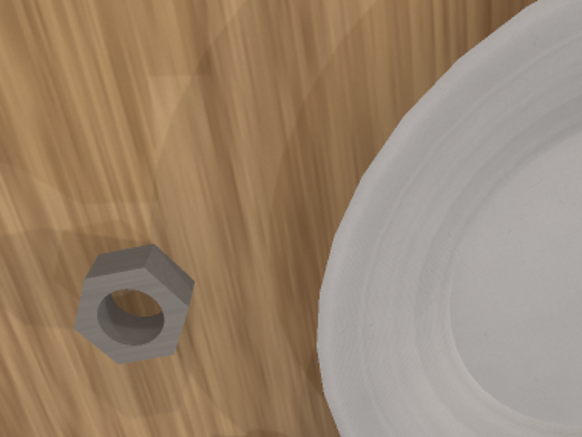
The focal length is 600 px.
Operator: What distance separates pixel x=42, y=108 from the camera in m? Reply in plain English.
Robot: 0.139 m, roughly.
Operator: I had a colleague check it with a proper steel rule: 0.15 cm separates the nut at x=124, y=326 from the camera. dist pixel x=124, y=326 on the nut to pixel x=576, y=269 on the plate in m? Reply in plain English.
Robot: The distance is about 0.119 m.
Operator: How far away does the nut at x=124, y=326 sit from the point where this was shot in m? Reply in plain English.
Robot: 0.15 cm can't be right. It looks like about 0.155 m.
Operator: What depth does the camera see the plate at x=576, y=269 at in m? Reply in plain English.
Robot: The depth is 0.155 m.
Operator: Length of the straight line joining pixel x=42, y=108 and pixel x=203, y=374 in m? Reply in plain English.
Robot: They're about 0.083 m apart.
